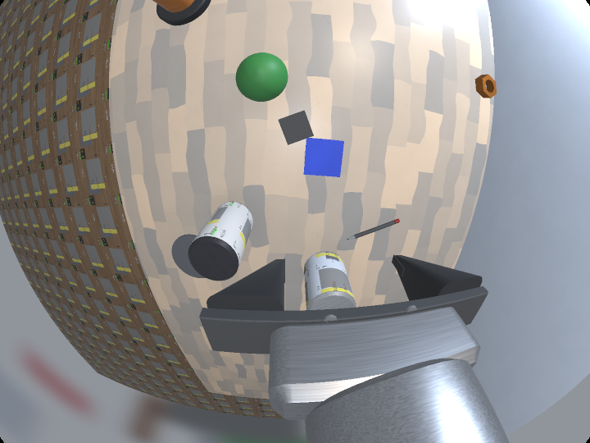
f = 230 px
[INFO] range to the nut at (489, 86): 0.248 metres
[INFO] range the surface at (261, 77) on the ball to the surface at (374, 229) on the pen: 0.29 metres
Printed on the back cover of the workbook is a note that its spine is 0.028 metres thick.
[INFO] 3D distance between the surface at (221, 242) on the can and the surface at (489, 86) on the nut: 0.507 metres
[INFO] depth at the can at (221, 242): 0.249 metres
